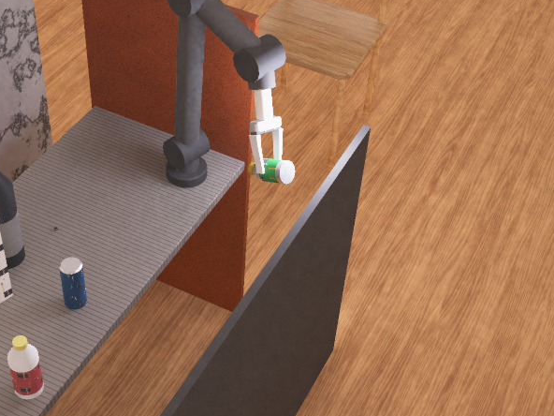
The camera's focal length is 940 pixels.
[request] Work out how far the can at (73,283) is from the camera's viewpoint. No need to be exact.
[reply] roughly 2.2 m
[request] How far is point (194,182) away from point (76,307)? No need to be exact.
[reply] roughly 0.5 m
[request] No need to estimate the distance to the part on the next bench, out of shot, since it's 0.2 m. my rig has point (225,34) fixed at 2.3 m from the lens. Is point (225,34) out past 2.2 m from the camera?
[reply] yep
